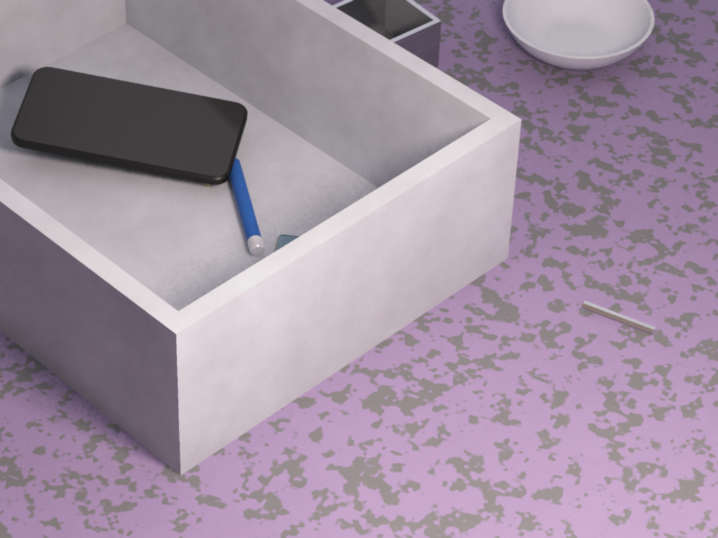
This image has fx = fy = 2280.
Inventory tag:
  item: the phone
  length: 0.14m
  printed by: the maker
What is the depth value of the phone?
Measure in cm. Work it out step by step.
Real span ≈ 14.0 cm (from the question)
Endpoints: (21, 104), (238, 146)
Span in pixels = √((238 − 21)² + (146 − 104)²) = 221 px
Distance from the camera = focal length × real span ÷ span in pixels = 2280 × 14.0 ÷ 221 = 144.4 cm
